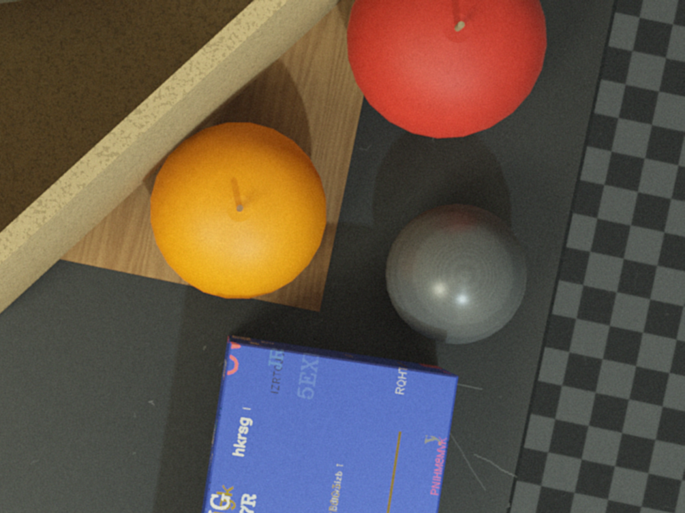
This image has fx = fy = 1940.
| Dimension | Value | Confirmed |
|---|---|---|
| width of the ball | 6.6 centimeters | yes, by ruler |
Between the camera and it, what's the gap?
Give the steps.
Real size = 6.6 cm (from the question)
Edges: (407, 224), (506, 323)
Size in the image = sqrt((506 - 407)^2 + (323 - 224)^2) = 140 px
Distance = focal length * real size / size in the image = 1940 * 6.6 / 140 = 91.5 cm
